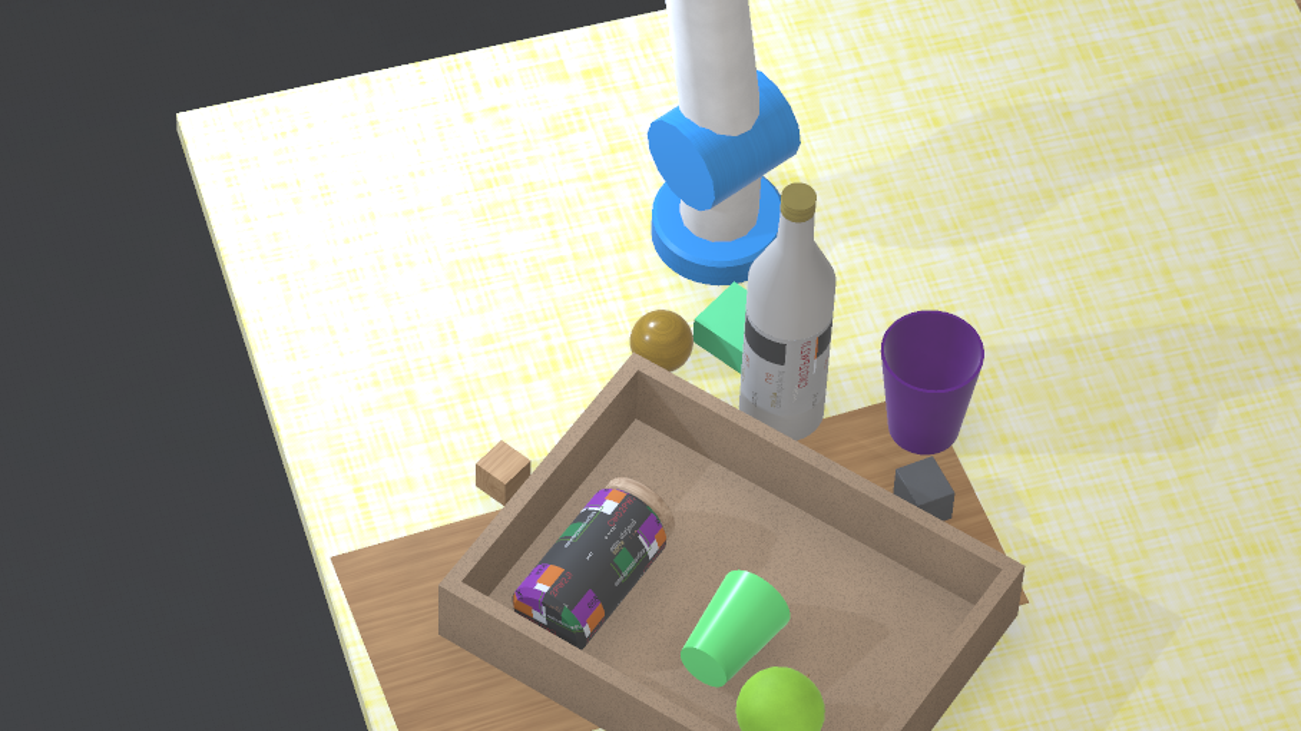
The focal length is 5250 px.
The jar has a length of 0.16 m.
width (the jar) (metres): 0.08
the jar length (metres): 0.16
